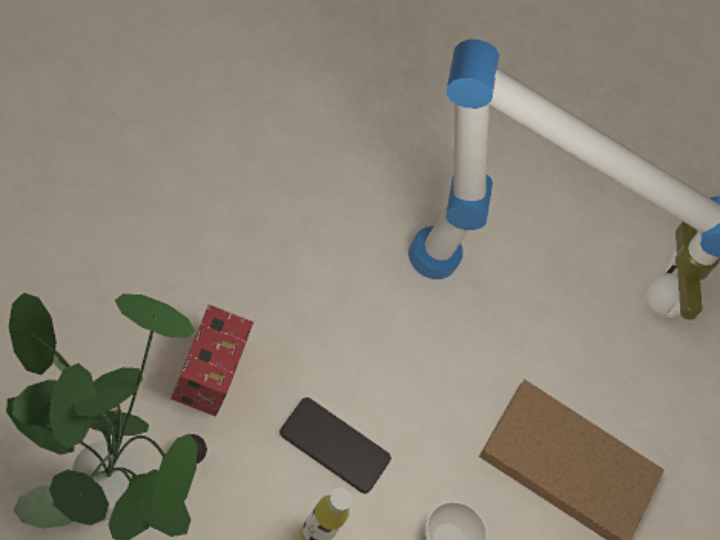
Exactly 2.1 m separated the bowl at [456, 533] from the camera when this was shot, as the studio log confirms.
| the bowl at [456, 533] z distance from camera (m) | 2.1 |
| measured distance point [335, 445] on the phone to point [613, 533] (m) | 0.4 |
